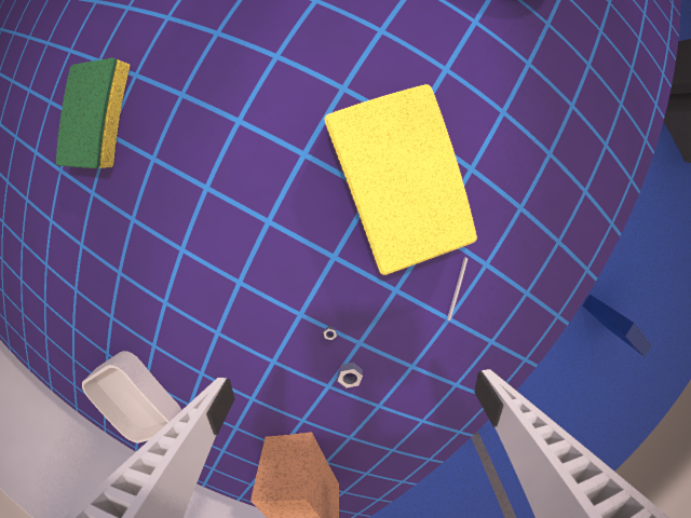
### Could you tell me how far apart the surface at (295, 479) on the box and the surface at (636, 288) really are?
2179 mm

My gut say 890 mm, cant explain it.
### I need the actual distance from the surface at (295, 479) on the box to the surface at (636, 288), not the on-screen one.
2179 mm

